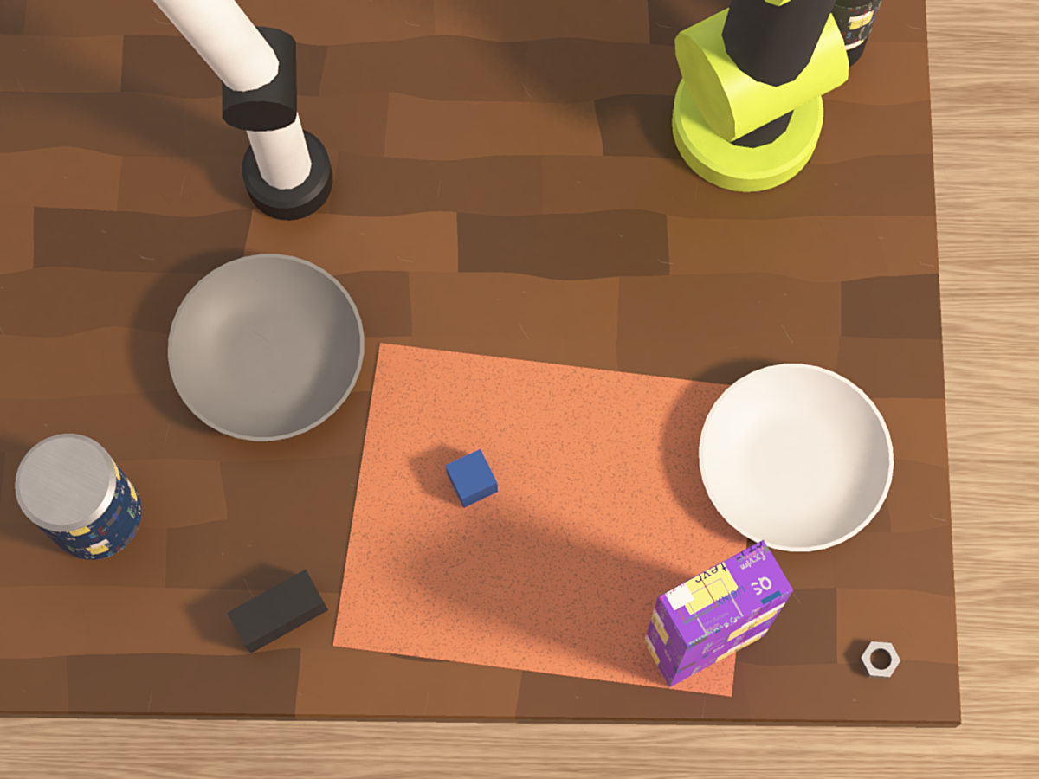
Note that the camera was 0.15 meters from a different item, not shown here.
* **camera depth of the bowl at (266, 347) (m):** 1.62
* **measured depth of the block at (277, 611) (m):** 1.53
